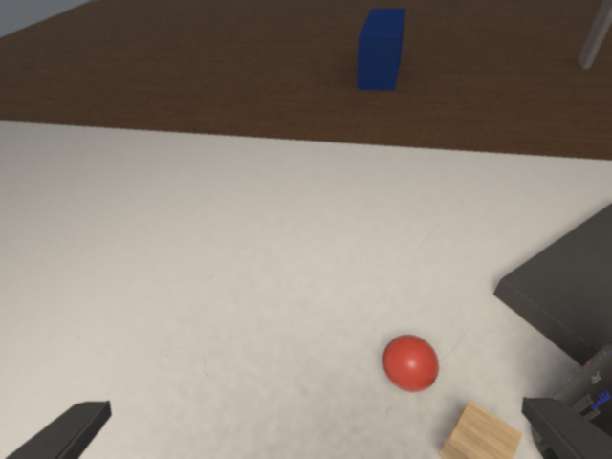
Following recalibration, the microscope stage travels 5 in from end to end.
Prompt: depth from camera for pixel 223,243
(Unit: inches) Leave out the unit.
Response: 16.2

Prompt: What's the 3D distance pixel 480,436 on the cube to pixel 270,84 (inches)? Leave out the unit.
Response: 93.9

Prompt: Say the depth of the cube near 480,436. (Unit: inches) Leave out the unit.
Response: 8.8

